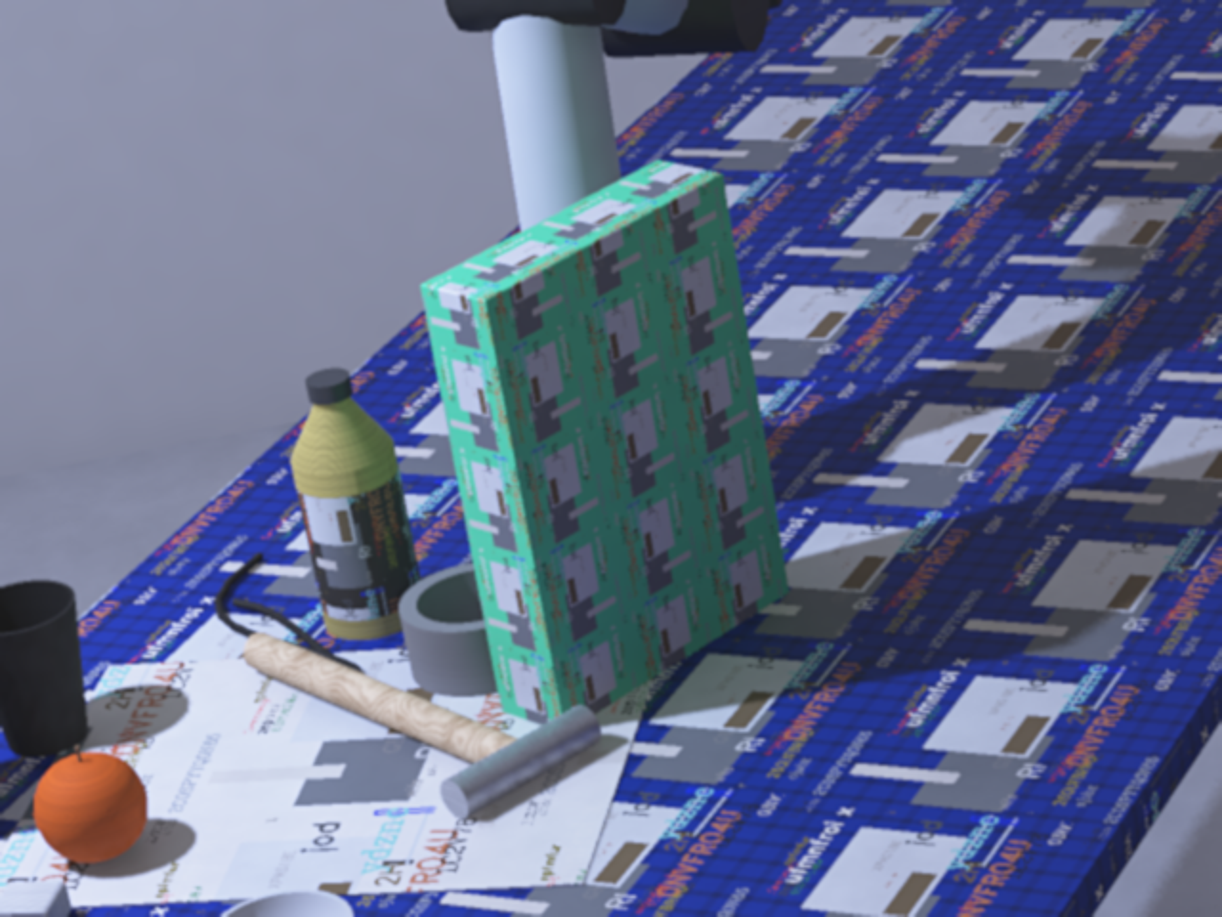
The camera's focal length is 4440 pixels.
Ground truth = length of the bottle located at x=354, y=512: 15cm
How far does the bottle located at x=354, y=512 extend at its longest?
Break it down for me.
True size = 15.0 cm (as stated)
So the length is 15.0 cm.
